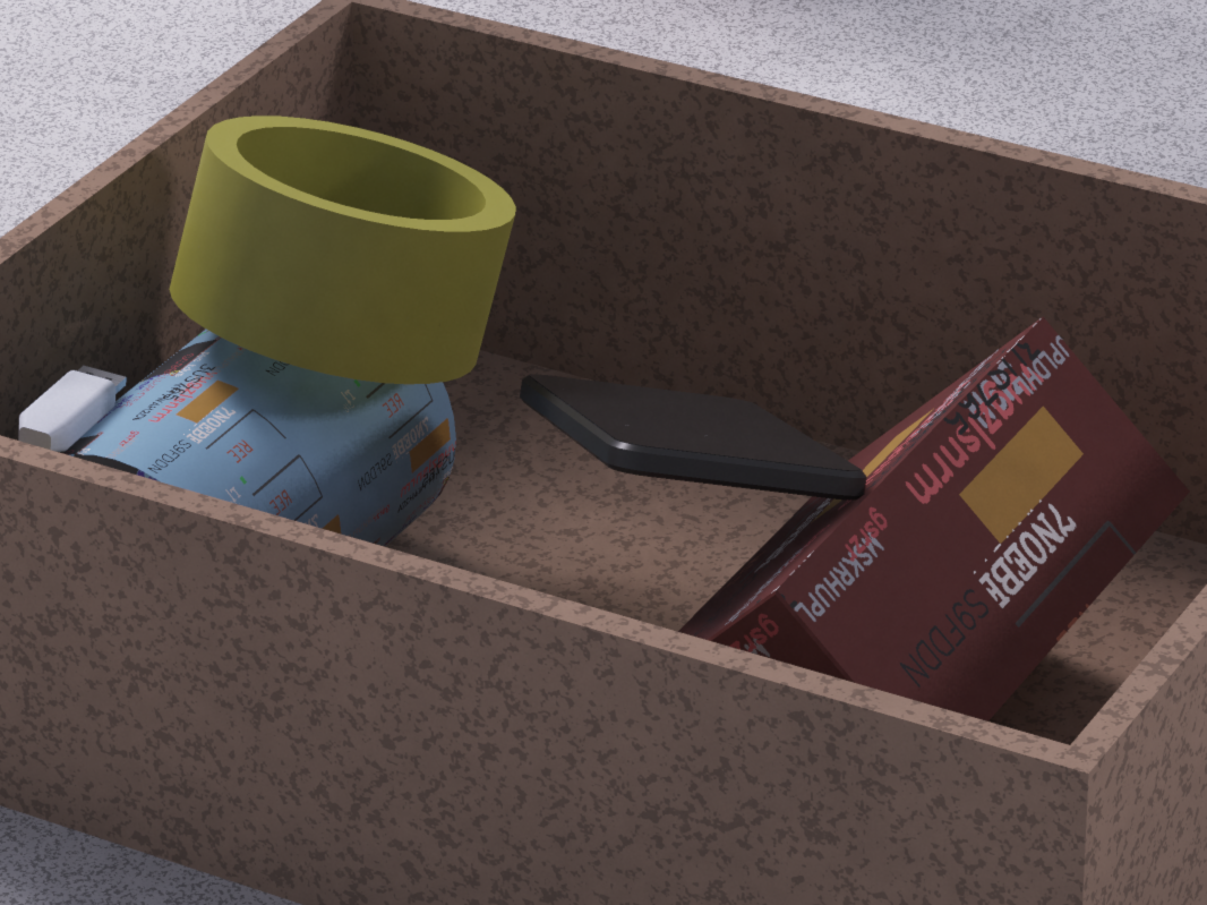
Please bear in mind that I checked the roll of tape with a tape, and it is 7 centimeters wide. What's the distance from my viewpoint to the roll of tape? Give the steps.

True span ≈ 7.0 cm (given)
Edges: (188, 212), (494, 289)
Span in the image = √((494 − 188)² + (289 − 212)²) = 316 px
Focal length ≈ 5230 px
Distance = focal length × true span / span in the image = 5230 × 7.0 / 316 = 115.9 cm
